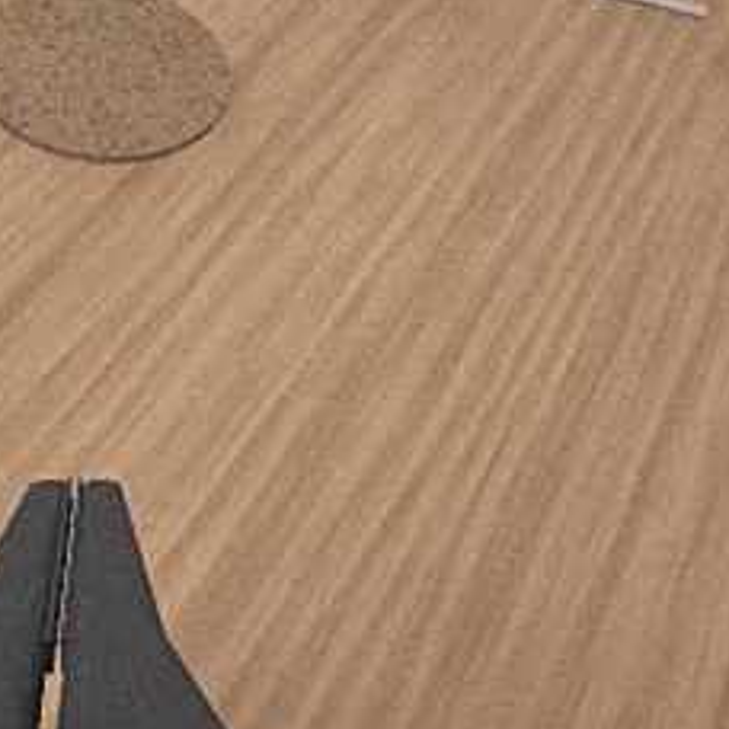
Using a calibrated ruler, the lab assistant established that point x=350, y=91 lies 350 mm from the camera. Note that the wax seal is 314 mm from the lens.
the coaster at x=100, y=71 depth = 318 mm
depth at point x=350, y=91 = 350 mm
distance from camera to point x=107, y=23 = 332 mm
